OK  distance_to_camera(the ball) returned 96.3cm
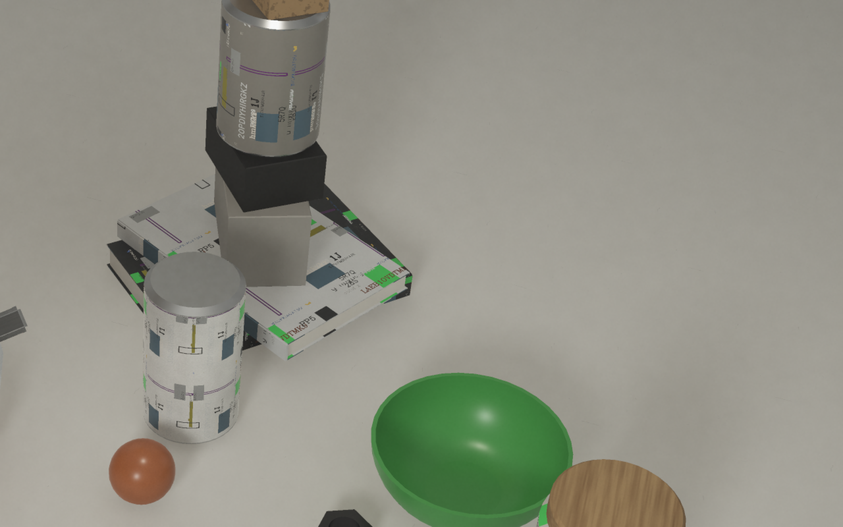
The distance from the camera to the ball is 96.3cm.
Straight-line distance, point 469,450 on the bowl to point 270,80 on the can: 29.1cm.
